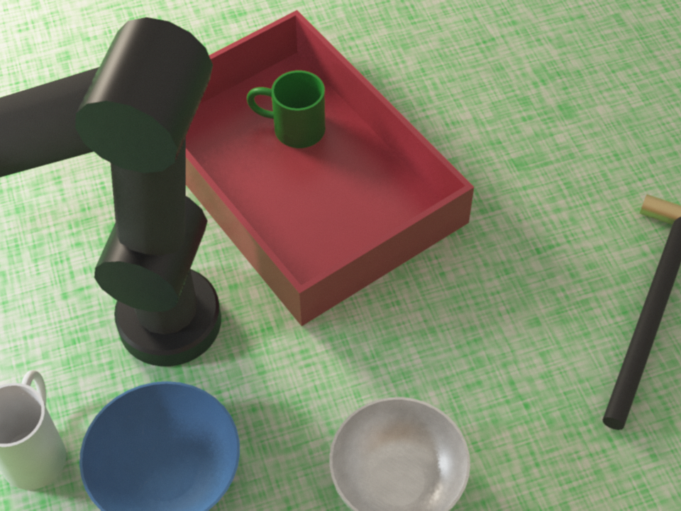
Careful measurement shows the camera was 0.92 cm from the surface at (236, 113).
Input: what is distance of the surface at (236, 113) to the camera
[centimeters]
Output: I think there's been a mix-up: it looks like 158 cm, not 0.92 cm.
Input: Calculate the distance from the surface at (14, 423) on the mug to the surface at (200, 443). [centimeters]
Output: ~21 cm
